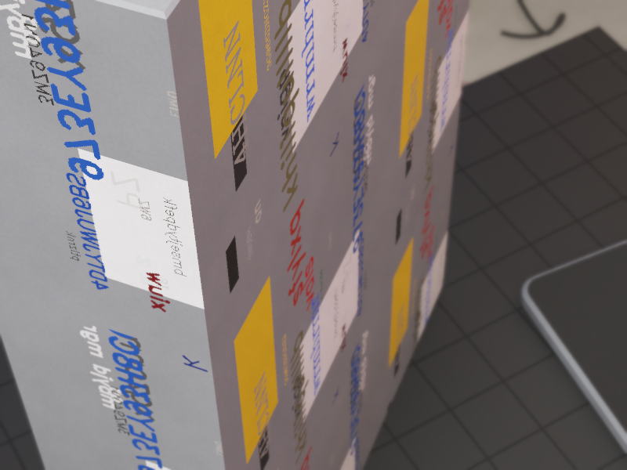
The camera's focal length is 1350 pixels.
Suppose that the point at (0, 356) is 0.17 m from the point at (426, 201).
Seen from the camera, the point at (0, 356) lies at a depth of 0.486 m.
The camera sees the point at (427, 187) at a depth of 0.418 m.
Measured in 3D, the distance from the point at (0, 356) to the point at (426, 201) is 0.17 m.
